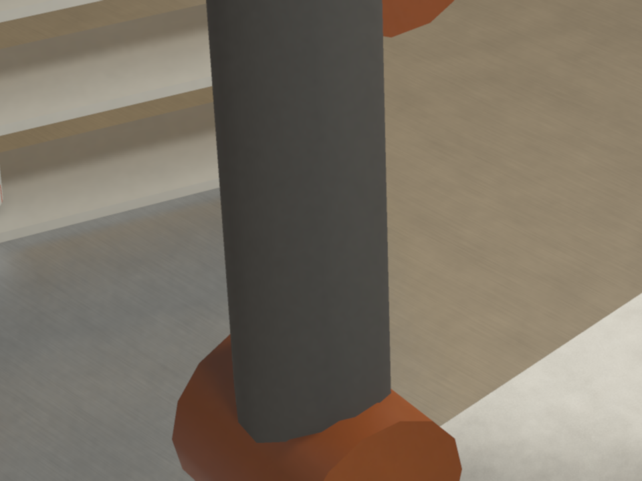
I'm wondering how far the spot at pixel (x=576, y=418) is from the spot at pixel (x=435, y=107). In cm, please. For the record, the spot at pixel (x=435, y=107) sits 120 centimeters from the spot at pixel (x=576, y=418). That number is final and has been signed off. 120 centimeters
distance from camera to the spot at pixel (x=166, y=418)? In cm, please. 167 centimeters
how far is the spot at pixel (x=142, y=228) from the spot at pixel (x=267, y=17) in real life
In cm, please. 135.1 centimeters
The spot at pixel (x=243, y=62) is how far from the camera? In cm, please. 56 centimeters
